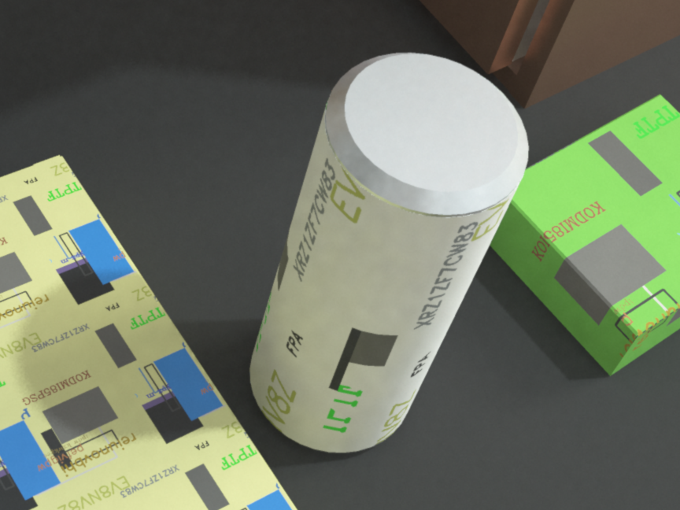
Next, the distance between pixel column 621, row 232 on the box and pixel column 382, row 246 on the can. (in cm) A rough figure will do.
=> 16cm
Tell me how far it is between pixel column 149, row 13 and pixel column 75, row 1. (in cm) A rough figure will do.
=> 3cm
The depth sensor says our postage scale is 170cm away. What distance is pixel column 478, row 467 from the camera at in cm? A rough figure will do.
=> 47cm
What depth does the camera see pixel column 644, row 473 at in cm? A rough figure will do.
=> 48cm
